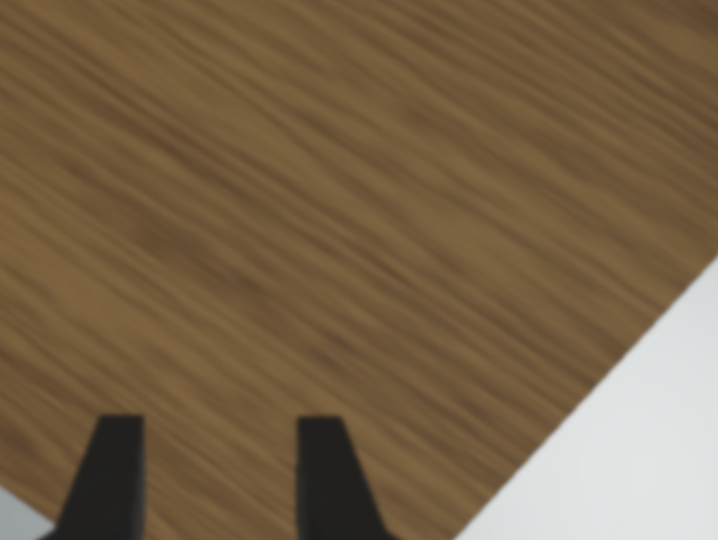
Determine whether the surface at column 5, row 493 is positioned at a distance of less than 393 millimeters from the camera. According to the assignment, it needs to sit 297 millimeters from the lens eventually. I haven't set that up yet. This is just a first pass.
No.

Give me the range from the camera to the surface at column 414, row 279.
The depth is 397 millimeters.

